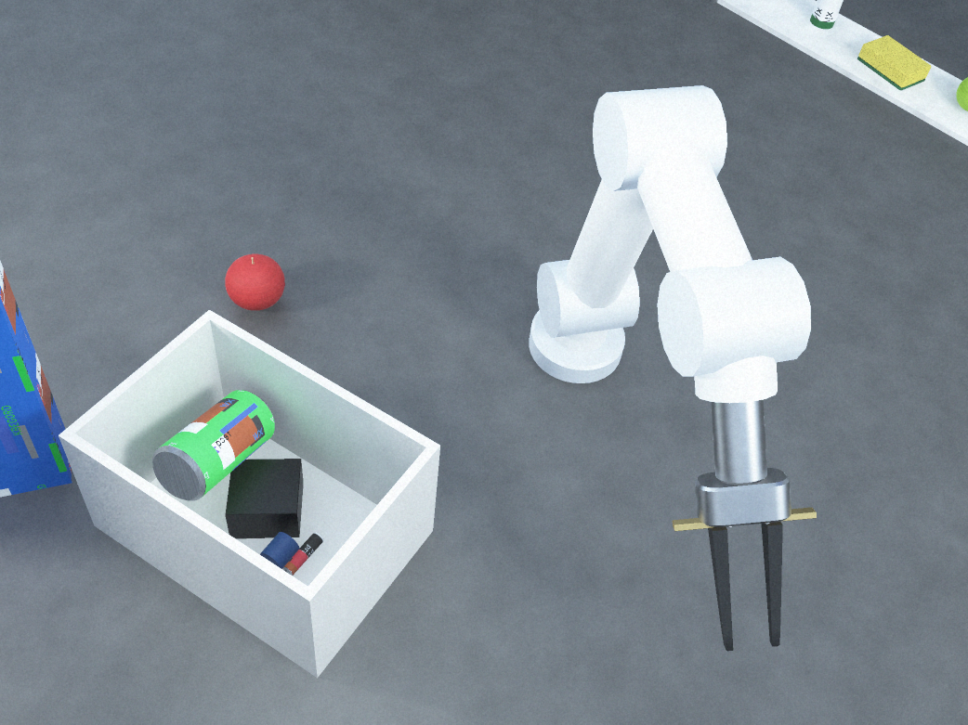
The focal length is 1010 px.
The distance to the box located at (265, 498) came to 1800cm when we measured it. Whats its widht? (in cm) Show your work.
1800cm can't be right, so I'll go by the picture.
Depth: about 106.9 cm
Endpoints: (228, 498), (301, 498)
Span in the image = 301 - 228 = 73 px
True span = depth * span in the image / focal length = 106.9 * 73 / 1010 = 7.7 cm
